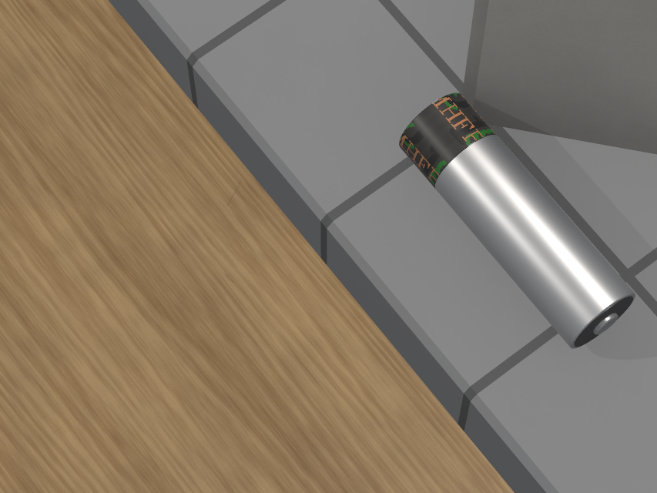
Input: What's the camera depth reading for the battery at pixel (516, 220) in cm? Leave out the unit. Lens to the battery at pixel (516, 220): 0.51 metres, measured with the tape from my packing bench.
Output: 51
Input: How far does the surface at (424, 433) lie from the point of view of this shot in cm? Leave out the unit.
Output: 125.3
